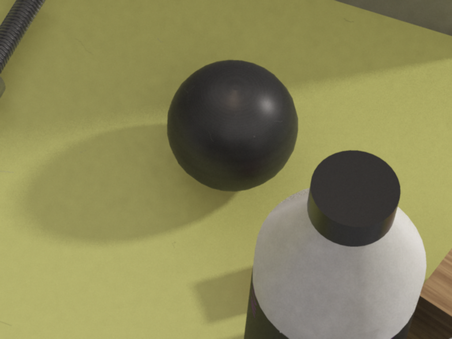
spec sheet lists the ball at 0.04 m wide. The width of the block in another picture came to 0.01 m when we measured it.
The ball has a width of 0.04 m.
